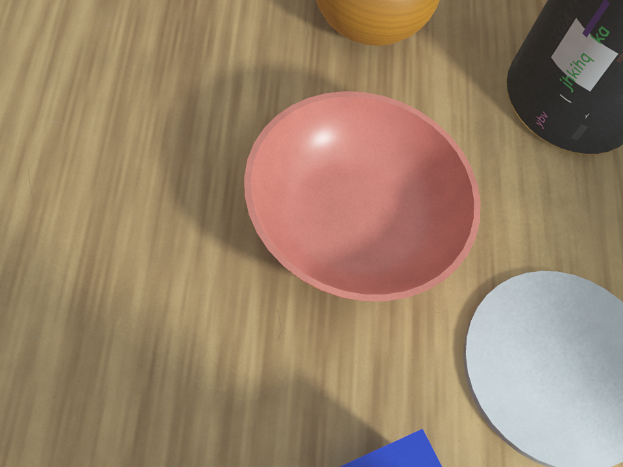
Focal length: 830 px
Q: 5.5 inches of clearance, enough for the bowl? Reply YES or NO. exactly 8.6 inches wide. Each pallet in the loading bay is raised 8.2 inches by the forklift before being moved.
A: NO.
